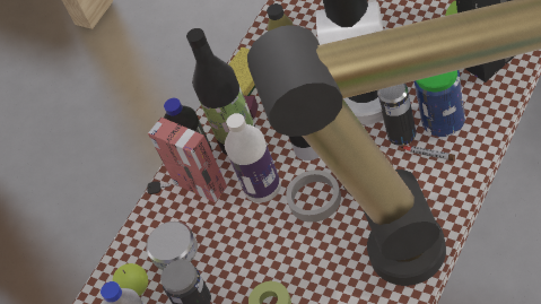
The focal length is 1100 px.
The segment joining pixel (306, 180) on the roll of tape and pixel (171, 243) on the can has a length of 0.9ft.
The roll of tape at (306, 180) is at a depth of 6.5ft.
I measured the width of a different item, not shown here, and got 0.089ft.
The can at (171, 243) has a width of 0.3ft.
